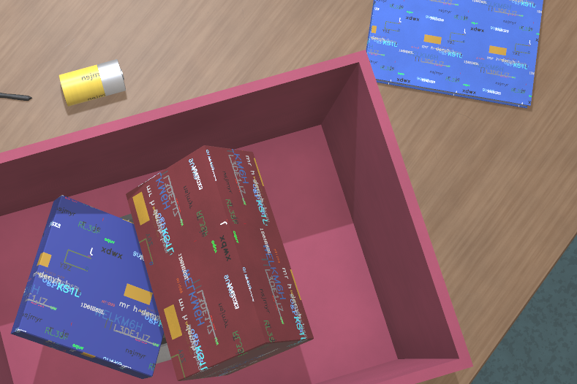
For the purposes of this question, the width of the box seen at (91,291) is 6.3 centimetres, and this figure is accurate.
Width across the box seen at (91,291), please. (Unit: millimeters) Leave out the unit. 63
